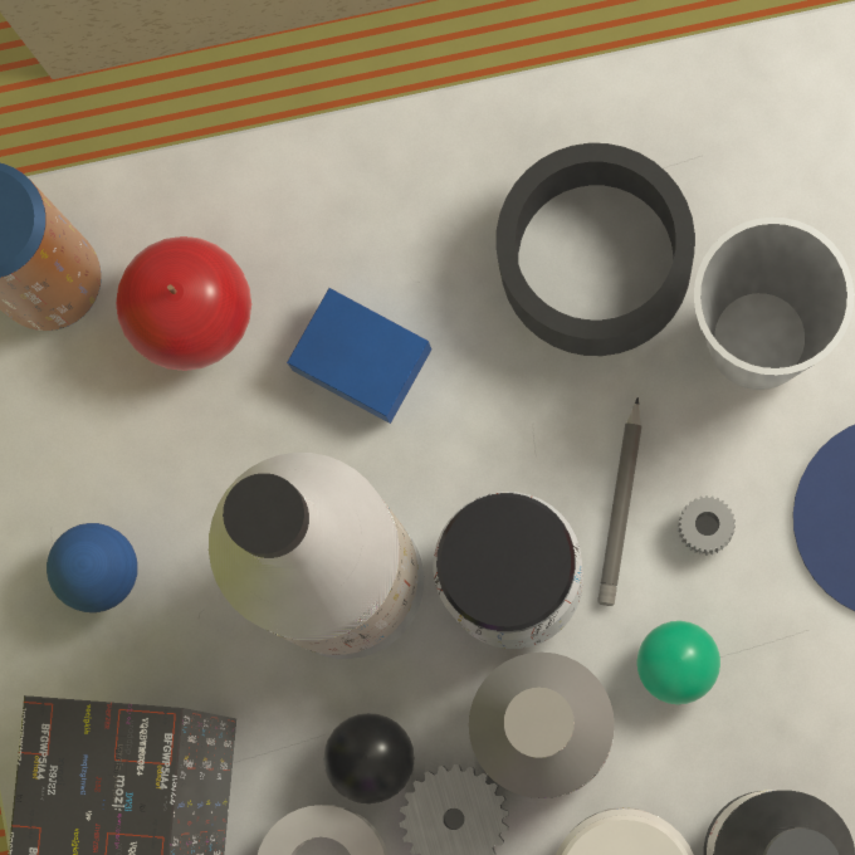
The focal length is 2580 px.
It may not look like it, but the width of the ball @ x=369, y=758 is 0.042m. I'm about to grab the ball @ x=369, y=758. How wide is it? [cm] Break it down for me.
Actual size ≈ 4.2 cm, as given
So the width is 4.2 cm.
